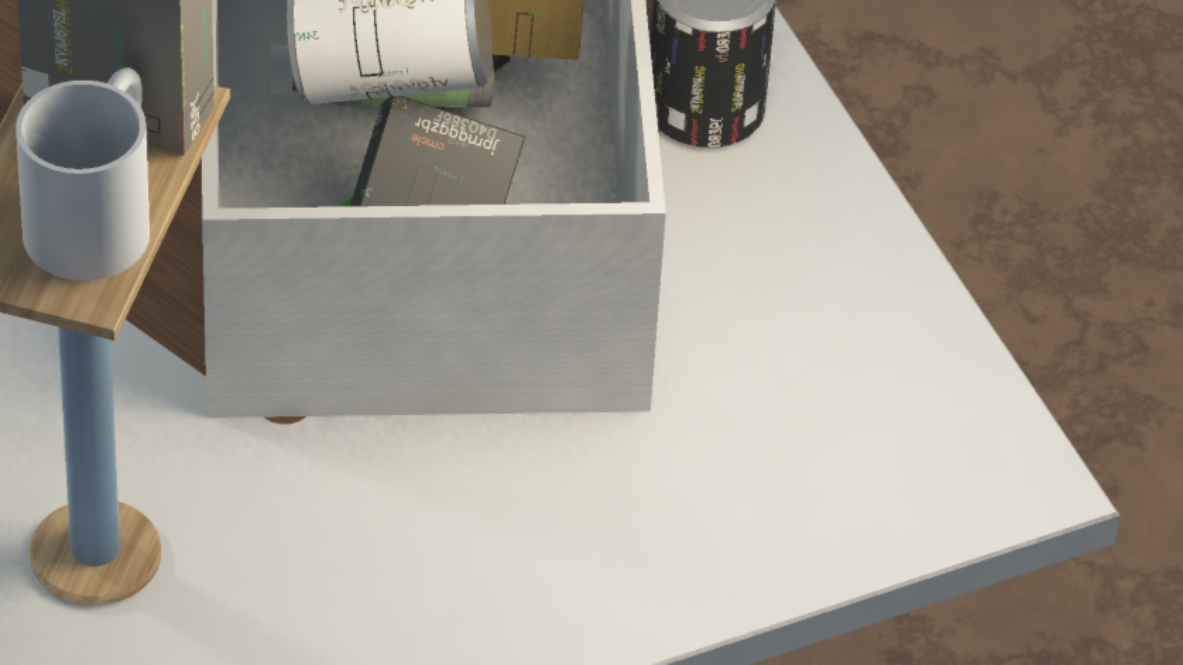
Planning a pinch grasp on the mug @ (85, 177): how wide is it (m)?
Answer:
0.06 metres
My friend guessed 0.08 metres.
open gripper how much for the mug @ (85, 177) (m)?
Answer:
0.06 metres
